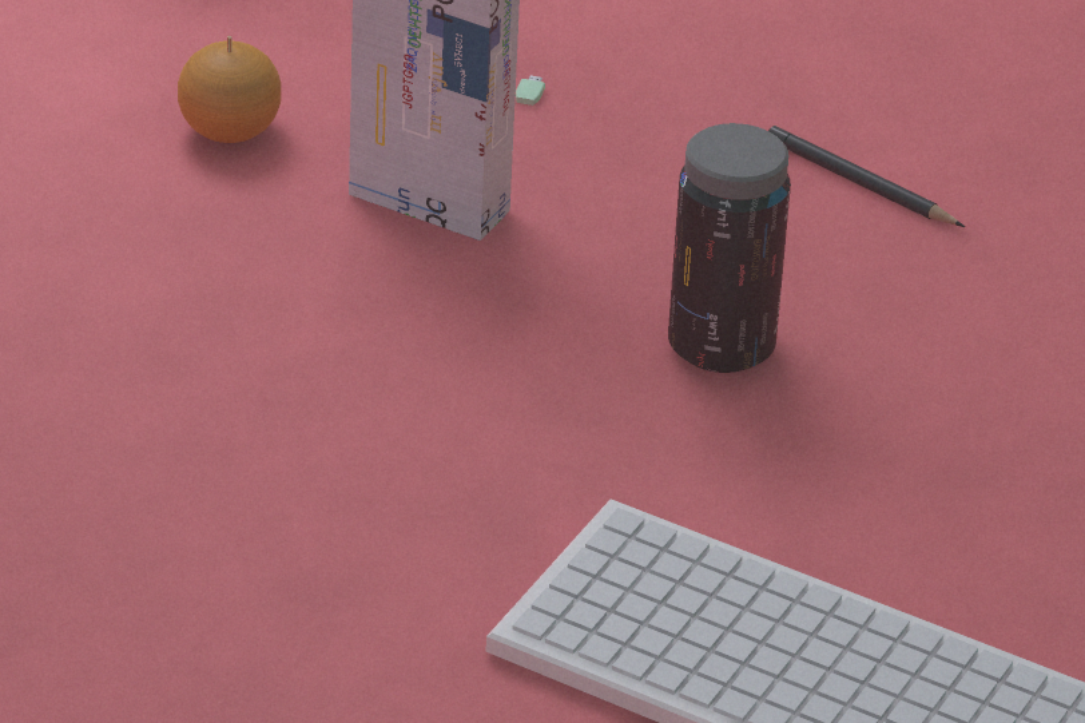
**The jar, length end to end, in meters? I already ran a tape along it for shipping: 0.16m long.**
0.16

